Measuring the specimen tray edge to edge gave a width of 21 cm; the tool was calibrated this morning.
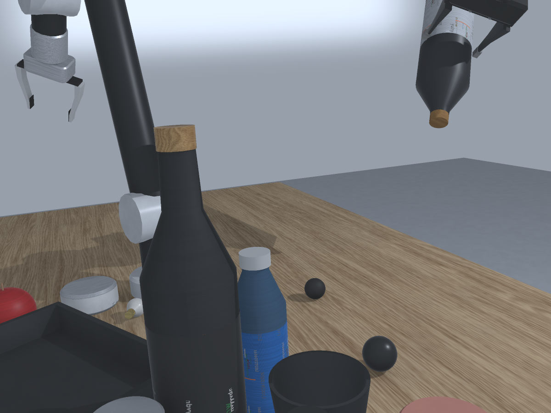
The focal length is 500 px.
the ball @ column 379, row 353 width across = 4 cm.
